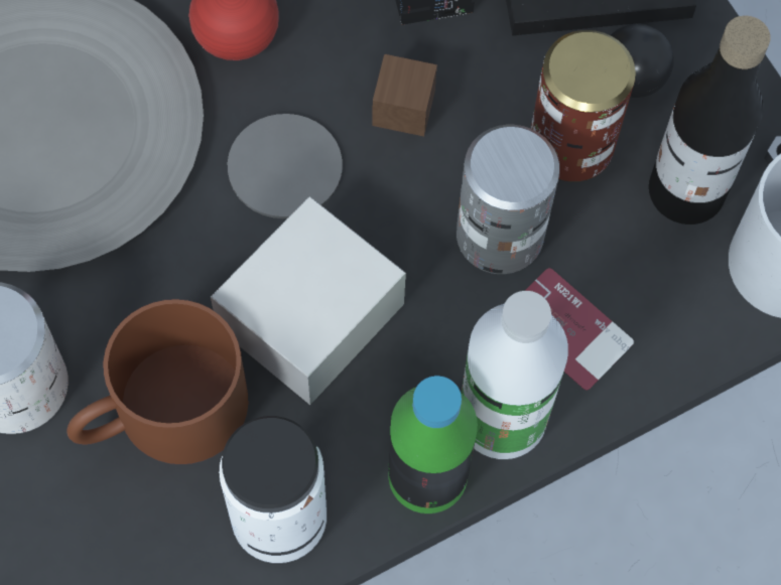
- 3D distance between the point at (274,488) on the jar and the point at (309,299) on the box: 17.8 cm
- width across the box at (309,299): 11.6 cm
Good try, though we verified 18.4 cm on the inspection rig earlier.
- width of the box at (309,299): 18.4 cm
